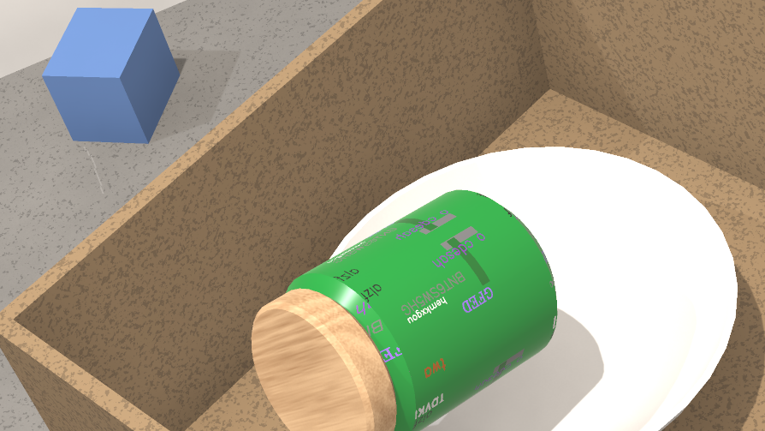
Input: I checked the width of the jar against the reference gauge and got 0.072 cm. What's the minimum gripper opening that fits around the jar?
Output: About 0.072 m, going by the photo. Is 0.072 cm a typo?
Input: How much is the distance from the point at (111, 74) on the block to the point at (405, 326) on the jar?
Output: 0.291 m.
